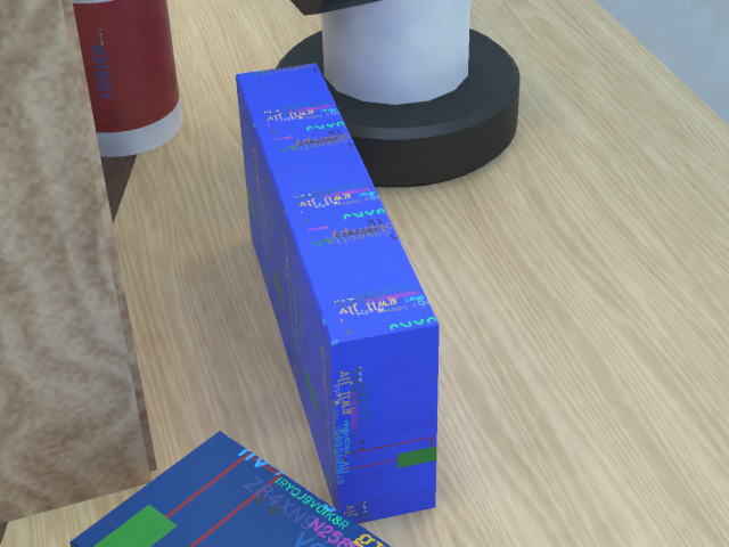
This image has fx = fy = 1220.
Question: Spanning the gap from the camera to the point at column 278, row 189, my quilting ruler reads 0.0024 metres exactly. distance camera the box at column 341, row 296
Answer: Approximately 0.408 metres.

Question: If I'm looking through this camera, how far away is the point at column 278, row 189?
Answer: 0.0024 metres can't be right. It looks like about 0.46 metres.

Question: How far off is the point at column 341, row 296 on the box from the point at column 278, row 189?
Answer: They're about 0.07 metres apart.

